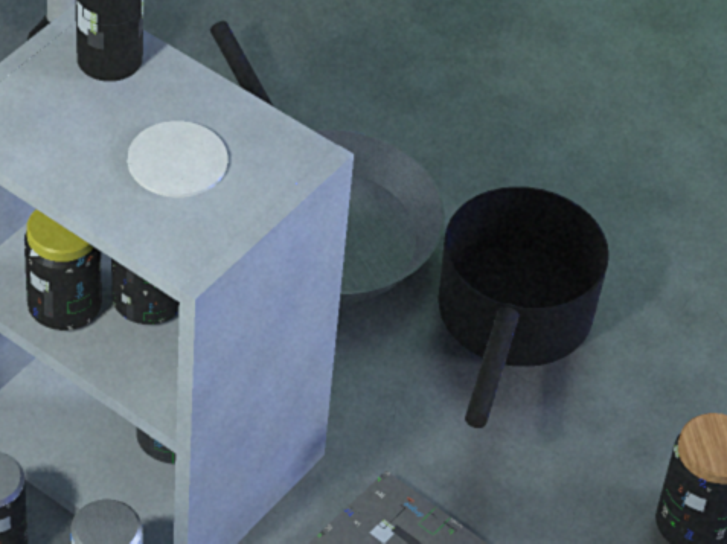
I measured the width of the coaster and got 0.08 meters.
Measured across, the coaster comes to 0.08 meters.
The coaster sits 2.04 meters from the camera.
